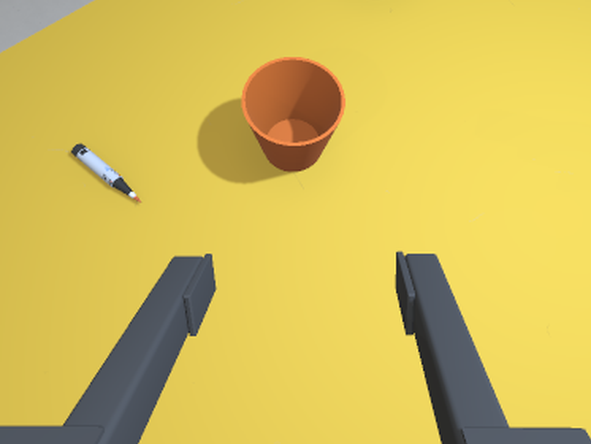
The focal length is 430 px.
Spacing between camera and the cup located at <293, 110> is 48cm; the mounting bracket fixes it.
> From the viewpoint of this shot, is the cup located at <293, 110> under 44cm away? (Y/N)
N
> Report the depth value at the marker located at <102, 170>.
~46.4cm
